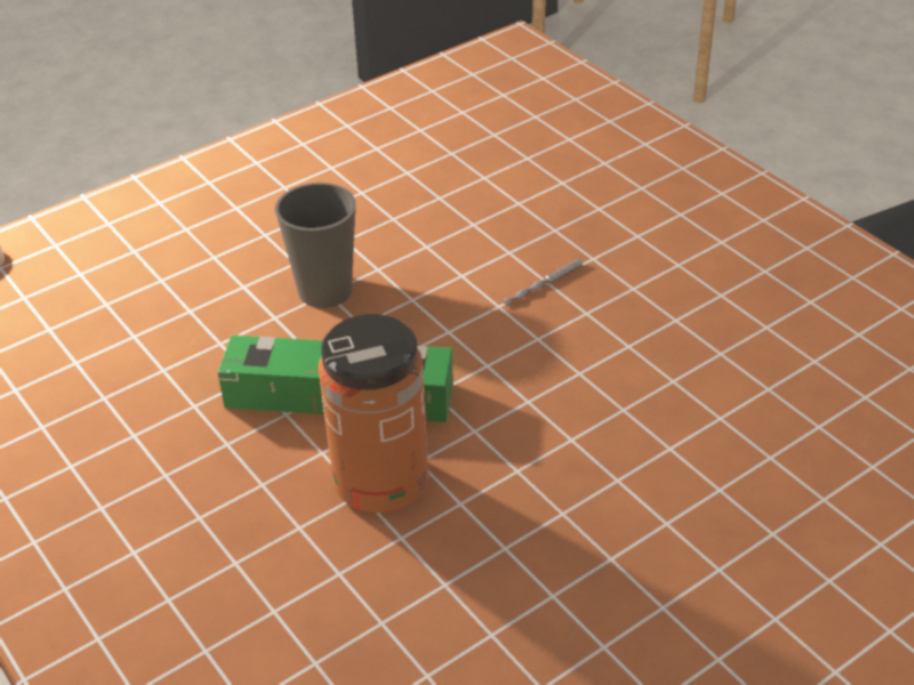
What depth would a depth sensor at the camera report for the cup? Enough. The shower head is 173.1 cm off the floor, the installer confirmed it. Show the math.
Actual size ≈ 6.0 cm
Opposite edges: (285, 245), (353, 245)
Size in the image = 353 - 285 = 68 px
Focal length ≈ 1370 px
Depth = focal length * actual size / size in the image = 1370 * 6.0 / 68 = 120.9 cm
